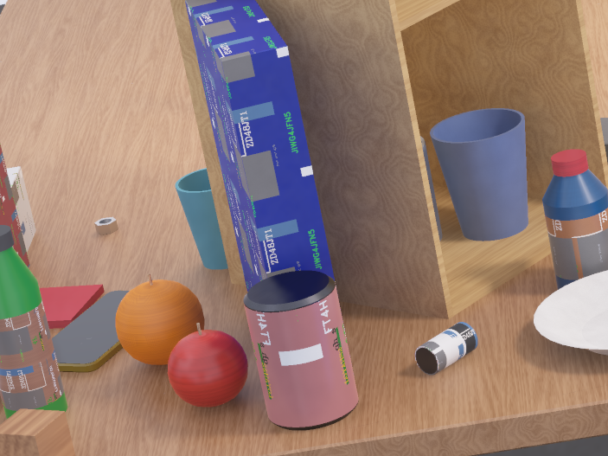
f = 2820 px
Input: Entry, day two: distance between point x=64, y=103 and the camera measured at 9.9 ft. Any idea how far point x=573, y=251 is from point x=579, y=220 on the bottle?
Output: 0.1 ft.
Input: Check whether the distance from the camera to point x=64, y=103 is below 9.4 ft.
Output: No.
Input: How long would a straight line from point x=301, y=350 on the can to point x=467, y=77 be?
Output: 1.5 ft.
